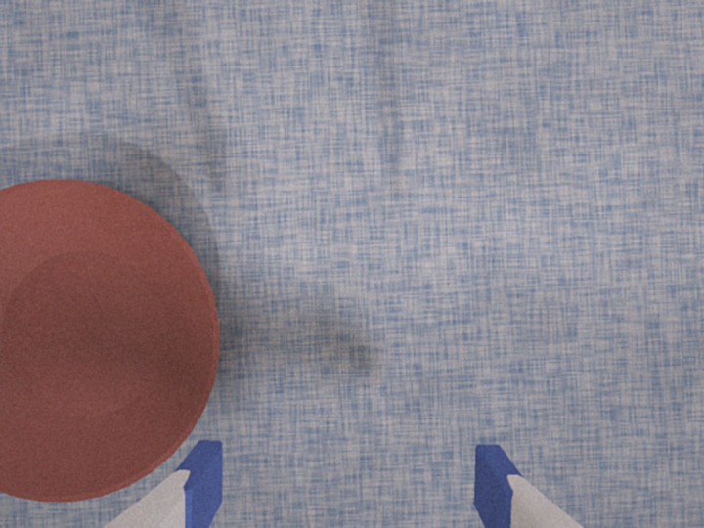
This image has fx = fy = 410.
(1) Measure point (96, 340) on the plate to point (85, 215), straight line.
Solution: 6.6 centimetres.
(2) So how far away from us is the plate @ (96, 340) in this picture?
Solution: 21.5 centimetres.
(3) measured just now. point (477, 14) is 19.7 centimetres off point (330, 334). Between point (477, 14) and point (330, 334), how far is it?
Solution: 19.7 centimetres.
